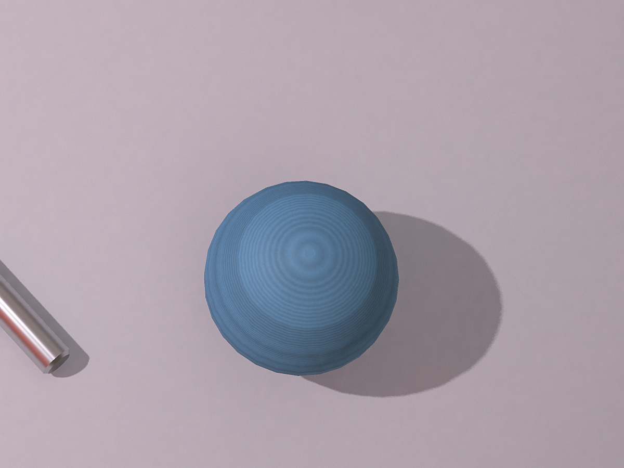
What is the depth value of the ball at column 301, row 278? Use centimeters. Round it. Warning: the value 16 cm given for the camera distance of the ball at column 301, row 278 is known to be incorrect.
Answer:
43 cm
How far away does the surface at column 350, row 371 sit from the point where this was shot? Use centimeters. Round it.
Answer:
49 cm
